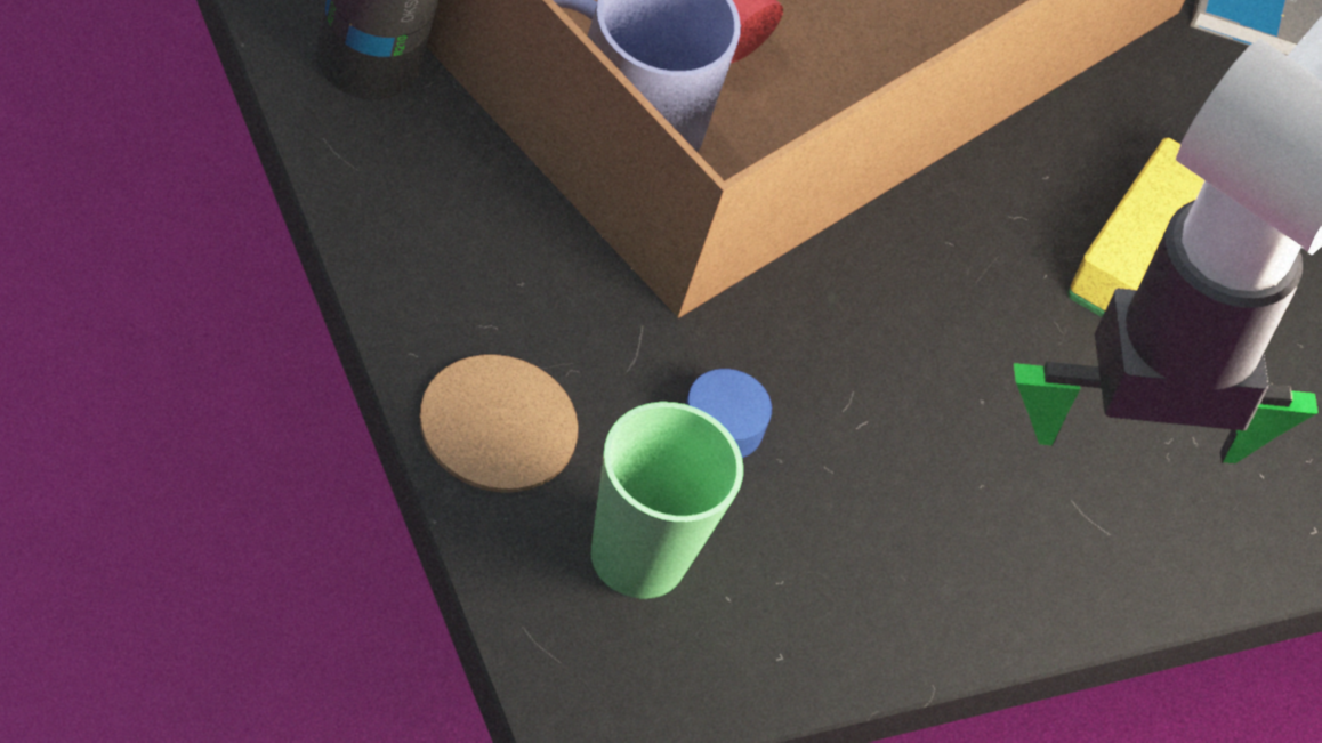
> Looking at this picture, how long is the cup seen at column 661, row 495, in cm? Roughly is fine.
11
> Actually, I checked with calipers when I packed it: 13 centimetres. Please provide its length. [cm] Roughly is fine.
13
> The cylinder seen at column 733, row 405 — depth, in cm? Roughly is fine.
323
